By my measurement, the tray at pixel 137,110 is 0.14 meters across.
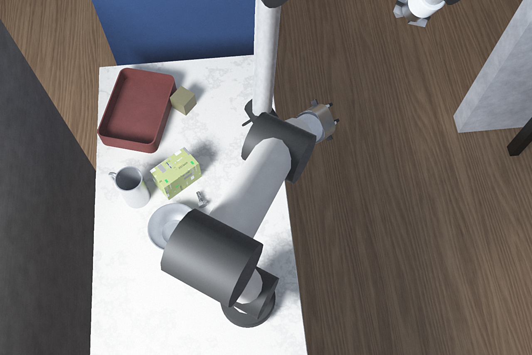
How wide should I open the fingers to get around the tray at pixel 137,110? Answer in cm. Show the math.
Actual size = 14.0 cm (your figure)
No estimate is needed, so the answer is 14.0 cm.
